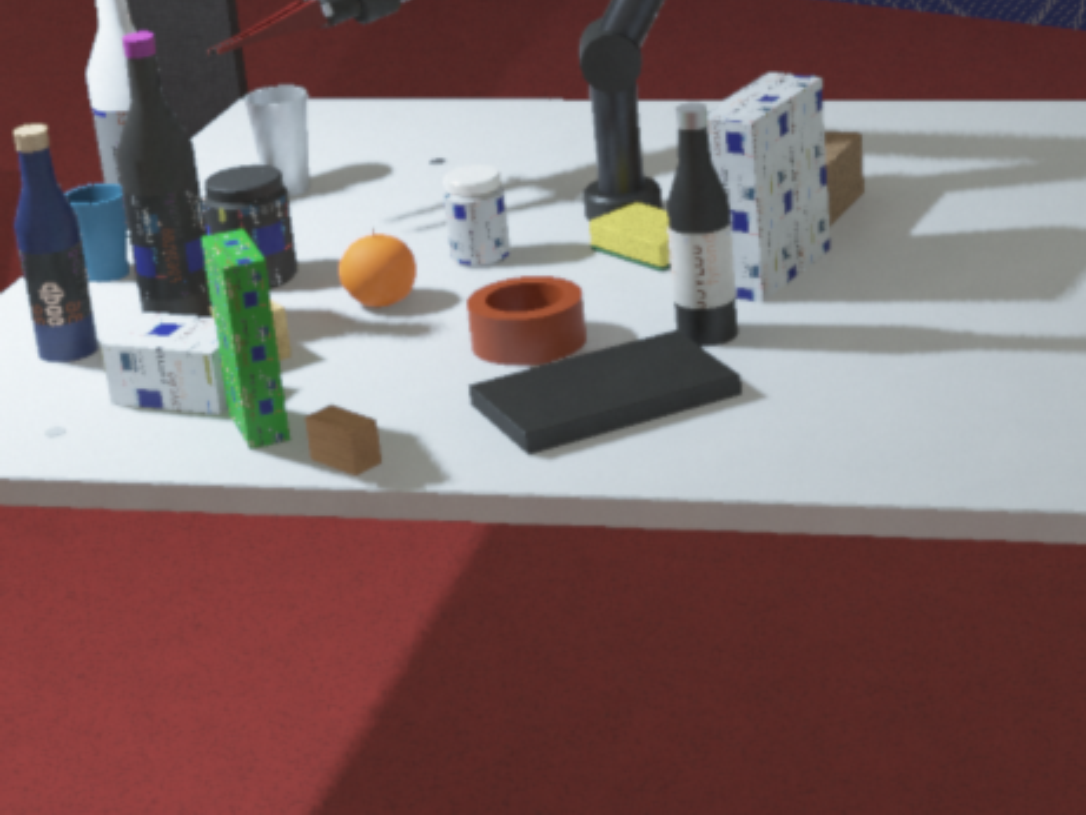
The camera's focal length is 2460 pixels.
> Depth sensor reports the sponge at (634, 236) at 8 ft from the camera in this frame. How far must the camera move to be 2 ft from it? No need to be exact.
6 ft.
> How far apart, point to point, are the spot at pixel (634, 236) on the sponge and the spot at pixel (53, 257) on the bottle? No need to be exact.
2 ft.
